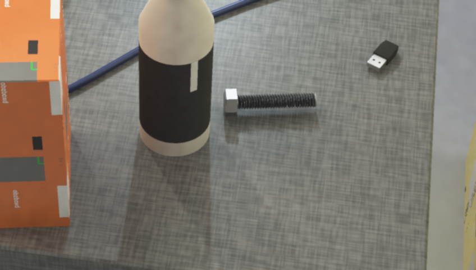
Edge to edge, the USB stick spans 1.5cm.
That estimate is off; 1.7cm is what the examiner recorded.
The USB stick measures 1.7cm across.
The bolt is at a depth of 118.3cm.
